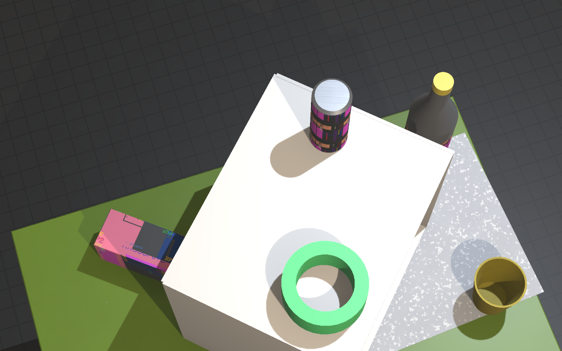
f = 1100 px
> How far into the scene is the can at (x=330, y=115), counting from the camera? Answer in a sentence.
The z-distance from the camera to the can at (x=330, y=115) is 1.41 meters.
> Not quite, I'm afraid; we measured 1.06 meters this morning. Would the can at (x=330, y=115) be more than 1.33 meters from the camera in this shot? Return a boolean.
false
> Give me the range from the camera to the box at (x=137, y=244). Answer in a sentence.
Seen from the camera, the box at (x=137, y=244) lies at a depth of 1.31 meters.
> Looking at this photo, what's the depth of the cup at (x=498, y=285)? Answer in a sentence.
Along the camera's viewing axis, the cup at (x=498, y=285) is 1.35 meters out.
